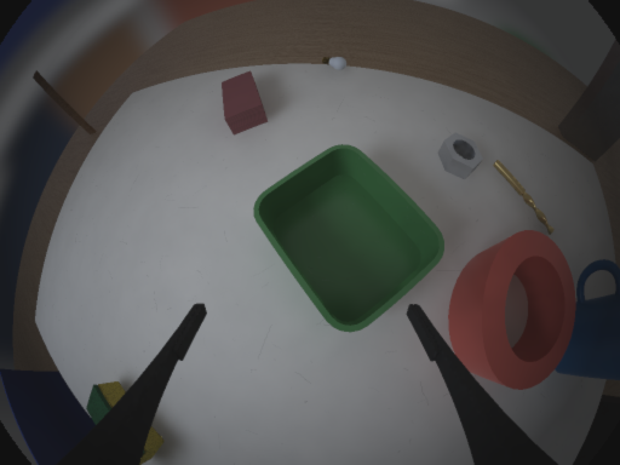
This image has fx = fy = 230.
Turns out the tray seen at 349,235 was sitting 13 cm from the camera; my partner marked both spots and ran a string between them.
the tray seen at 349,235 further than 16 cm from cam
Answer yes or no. No
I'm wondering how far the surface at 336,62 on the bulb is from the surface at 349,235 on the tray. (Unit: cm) 18 cm
